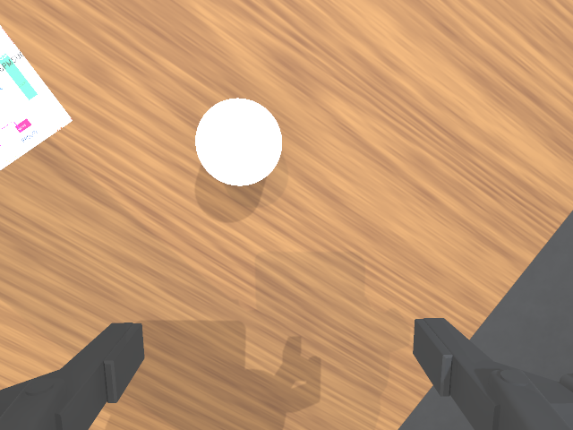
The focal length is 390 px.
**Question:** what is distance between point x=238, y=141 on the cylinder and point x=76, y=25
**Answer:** As the crow flies, point x=238, y=141 on the cylinder to point x=76, y=25 is 12.5 centimetres.

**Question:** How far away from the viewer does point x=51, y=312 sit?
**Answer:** Point x=51, y=312 sits 25.2 centimetres from the camera.

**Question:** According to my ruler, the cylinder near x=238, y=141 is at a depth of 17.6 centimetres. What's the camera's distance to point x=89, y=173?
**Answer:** The depth of point x=89, y=173 is 23 centimetres.

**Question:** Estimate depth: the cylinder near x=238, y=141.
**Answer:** Seen from the camera, the cylinder near x=238, y=141 lies at a depth of 17.6 centimetres.

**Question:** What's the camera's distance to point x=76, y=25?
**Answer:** The distance from the camera to point x=76, y=25 is 21.3 centimetres.

